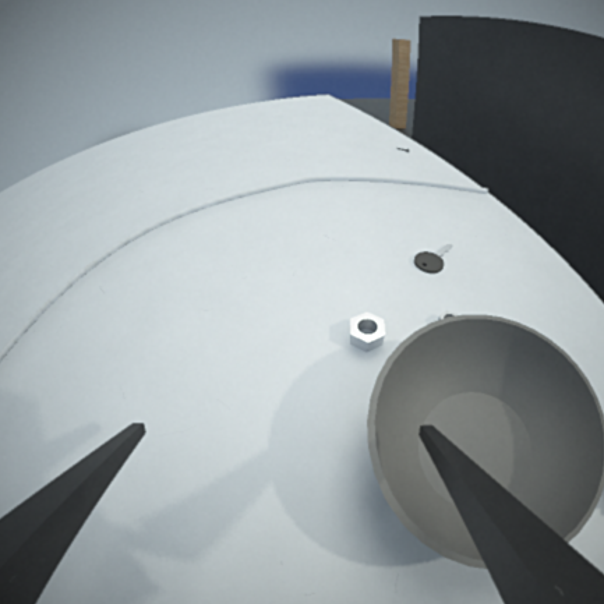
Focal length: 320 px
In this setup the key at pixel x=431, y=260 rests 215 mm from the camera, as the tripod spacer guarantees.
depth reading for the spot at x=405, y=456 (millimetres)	118
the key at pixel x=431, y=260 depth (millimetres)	215
